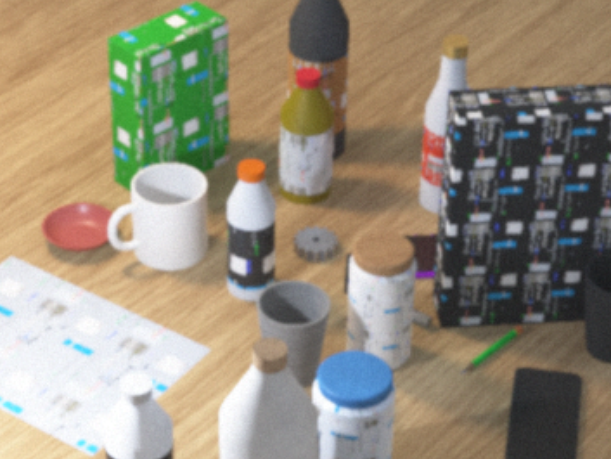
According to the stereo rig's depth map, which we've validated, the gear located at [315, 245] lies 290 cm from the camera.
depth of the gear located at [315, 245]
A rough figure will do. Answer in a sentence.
Relative to the camera, the gear located at [315, 245] sits at a depth of 290 cm.

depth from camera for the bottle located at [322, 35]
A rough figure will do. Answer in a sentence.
The camera sees the bottle located at [322, 35] at a depth of 297 cm.

